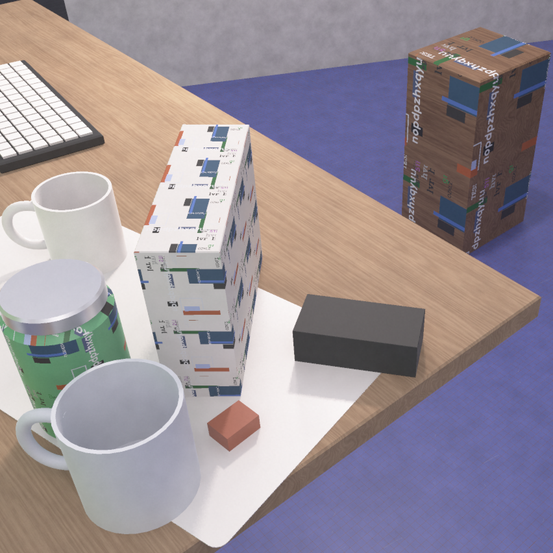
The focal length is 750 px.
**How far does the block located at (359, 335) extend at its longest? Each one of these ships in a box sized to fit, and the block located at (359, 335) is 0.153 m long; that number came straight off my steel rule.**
0.153 m

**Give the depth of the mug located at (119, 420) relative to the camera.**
0.79 m

